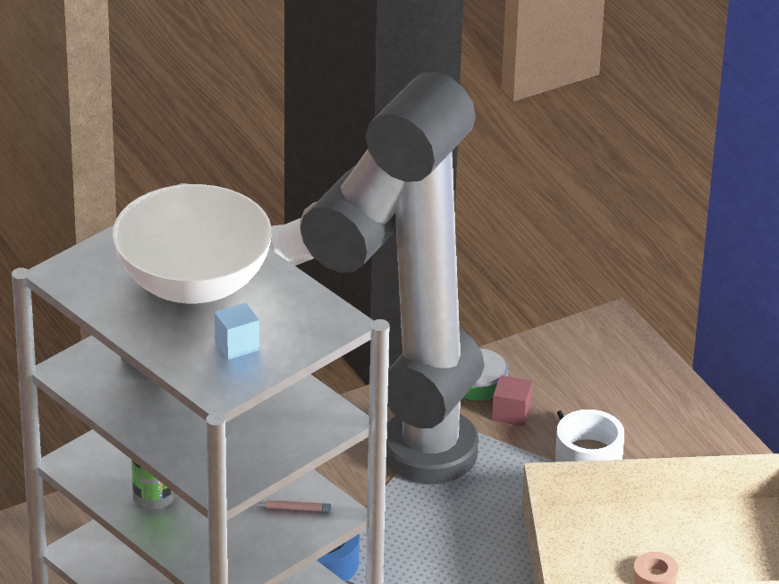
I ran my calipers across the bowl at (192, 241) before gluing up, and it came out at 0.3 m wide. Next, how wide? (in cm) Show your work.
Actual span ≈ 30.0 cm (your figure)
No estimate is needed, so the answer is 30.0 cm.
